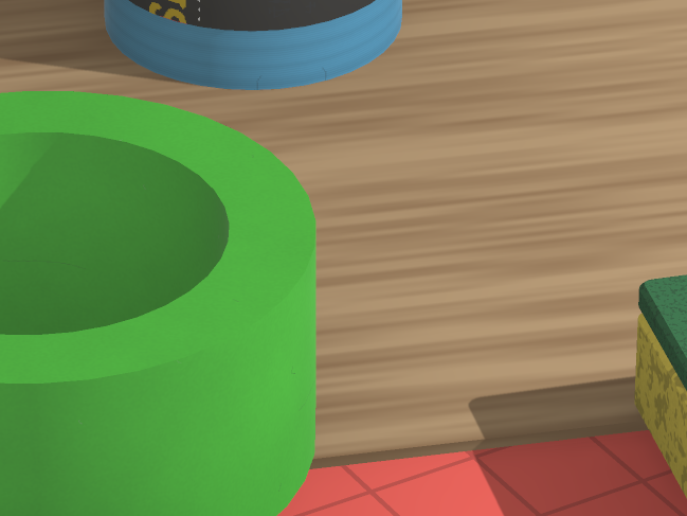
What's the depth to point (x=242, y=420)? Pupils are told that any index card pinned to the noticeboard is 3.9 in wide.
37.2 in

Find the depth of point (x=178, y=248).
39.3 in

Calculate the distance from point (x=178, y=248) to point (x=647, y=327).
3.8 in

